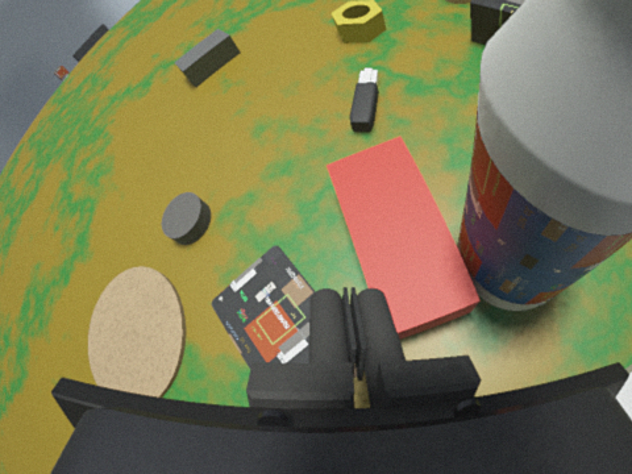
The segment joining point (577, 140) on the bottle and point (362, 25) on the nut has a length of 23.2 centimeters.
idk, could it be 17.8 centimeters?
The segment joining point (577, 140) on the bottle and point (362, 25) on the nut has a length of 23.2 centimeters.
